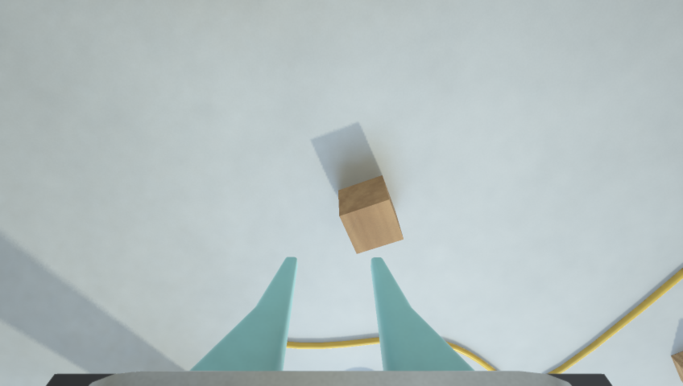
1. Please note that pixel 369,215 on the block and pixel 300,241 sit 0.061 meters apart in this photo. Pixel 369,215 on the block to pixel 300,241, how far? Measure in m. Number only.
0.061
